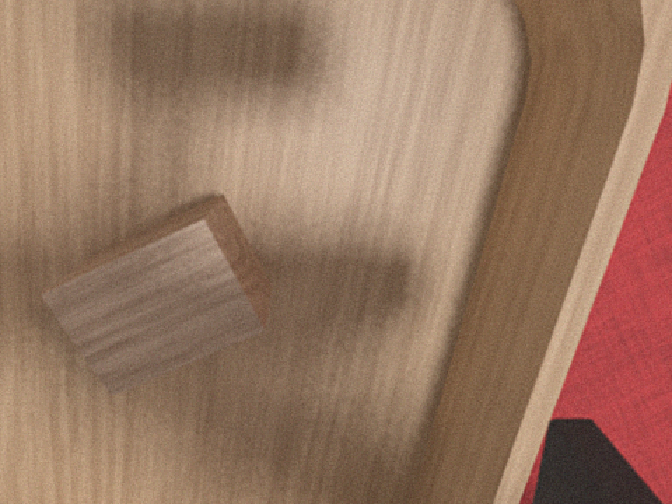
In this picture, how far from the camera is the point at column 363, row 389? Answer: about 19.8 cm
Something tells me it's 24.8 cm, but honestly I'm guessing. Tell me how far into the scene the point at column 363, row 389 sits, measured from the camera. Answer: about 19.8 cm
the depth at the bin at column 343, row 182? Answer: about 17.1 cm
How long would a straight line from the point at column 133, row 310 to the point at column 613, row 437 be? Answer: about 20.3 cm
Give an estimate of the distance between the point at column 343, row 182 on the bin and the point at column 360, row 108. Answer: about 2.5 cm
